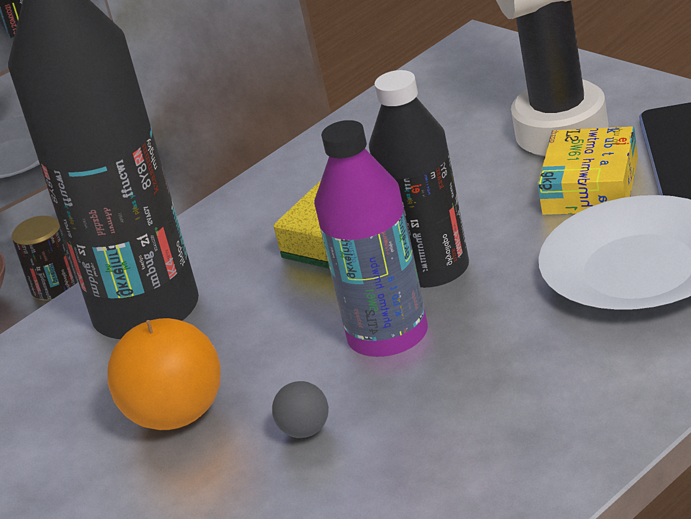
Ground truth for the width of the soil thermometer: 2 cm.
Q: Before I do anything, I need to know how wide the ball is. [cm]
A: My estimate is 4 cm.
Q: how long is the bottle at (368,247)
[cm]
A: About 18 cm.
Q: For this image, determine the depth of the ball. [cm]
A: Maybe 134 cm.
